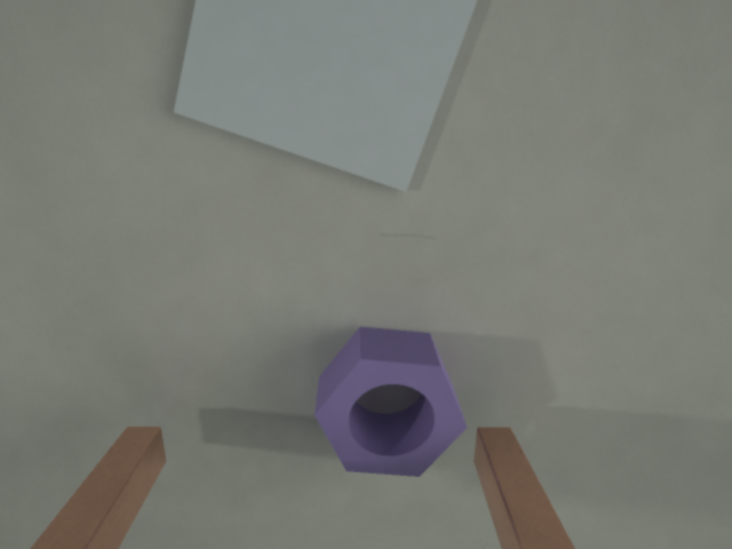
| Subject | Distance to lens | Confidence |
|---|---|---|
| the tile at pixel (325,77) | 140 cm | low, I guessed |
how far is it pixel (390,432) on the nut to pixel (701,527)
11 cm
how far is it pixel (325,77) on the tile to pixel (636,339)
10.4 cm
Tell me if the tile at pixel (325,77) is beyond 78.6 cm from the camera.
No
